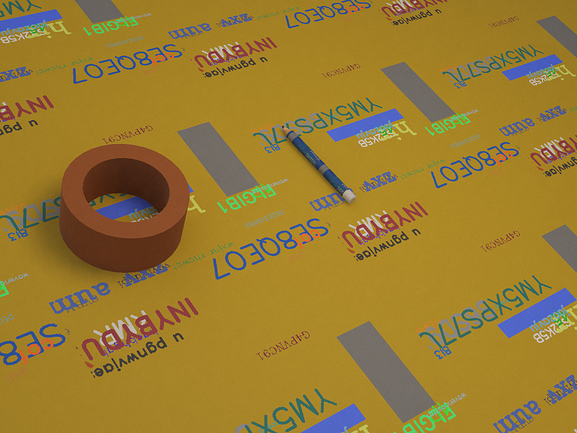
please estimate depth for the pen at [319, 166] 95.9 cm
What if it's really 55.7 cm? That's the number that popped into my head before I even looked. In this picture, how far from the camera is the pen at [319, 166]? 95.9 cm
